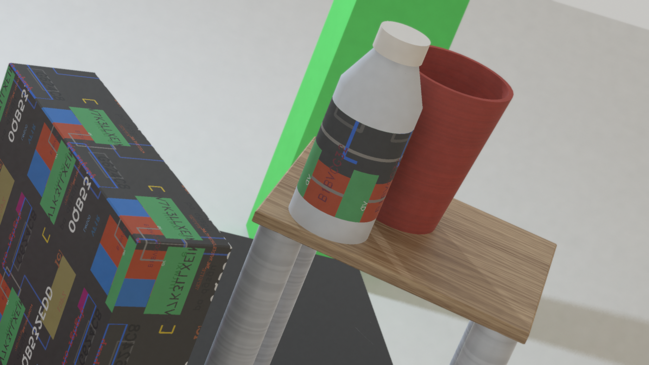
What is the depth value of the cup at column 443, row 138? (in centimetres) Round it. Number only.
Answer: 102
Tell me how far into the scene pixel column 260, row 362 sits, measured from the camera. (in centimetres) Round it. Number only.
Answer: 118
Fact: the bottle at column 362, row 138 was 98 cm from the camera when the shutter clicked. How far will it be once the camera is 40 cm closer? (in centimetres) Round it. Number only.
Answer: 58
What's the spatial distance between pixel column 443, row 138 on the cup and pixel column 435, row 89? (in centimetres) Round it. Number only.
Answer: 3
